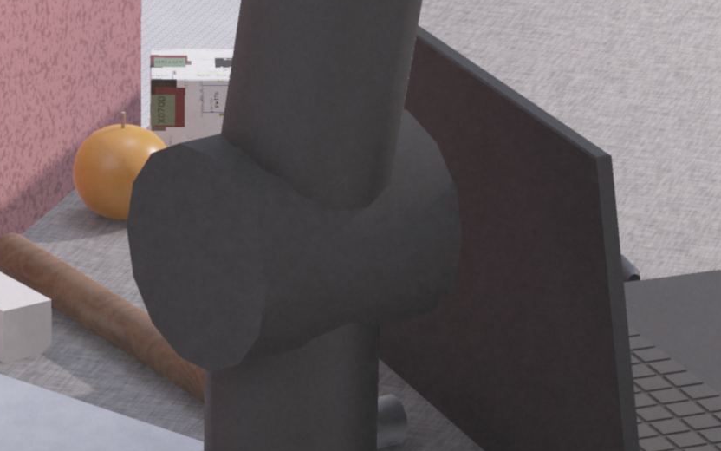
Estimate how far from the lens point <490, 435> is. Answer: 2.01 m
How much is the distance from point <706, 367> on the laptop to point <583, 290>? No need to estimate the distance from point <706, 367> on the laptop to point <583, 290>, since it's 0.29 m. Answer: 0.29 m
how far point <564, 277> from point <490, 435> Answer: 0.18 m
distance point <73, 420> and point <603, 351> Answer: 0.3 m
